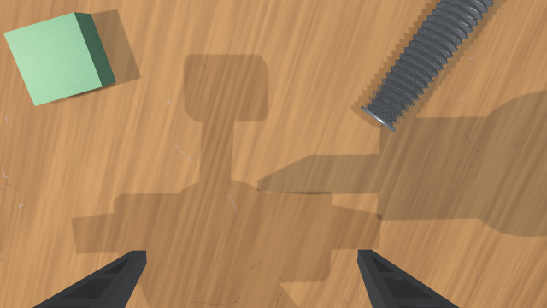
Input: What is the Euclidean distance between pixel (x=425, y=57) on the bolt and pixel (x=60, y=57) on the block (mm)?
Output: 154mm
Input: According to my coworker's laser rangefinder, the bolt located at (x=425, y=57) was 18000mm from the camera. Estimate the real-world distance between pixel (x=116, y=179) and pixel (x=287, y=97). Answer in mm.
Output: 95mm
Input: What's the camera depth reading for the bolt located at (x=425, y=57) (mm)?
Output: About 190mm, going by the photo. Is 18000mm a typo?
